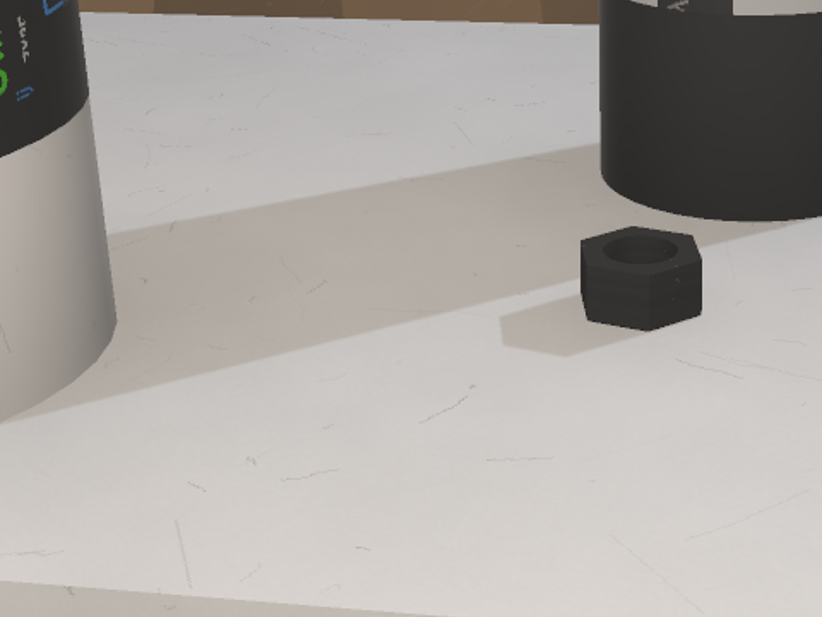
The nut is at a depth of 290 millimeters.
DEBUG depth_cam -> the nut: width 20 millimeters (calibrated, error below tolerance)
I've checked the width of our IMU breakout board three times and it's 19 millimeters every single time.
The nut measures 20 millimeters across.
